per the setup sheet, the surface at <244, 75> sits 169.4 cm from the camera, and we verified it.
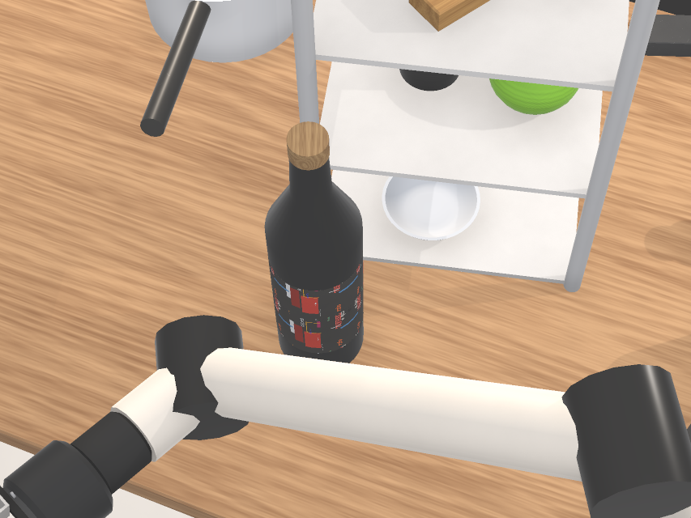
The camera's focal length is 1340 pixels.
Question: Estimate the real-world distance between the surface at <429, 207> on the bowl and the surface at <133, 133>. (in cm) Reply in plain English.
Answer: A string stretched from the surface at <429, 207> on the bowl to the surface at <133, 133> would measure 37.9 cm.

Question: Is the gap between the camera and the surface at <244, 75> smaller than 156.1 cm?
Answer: No.

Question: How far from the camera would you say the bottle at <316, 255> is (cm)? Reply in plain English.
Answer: The range from the camera to the bottle at <316, 255> is 127.3 cm.

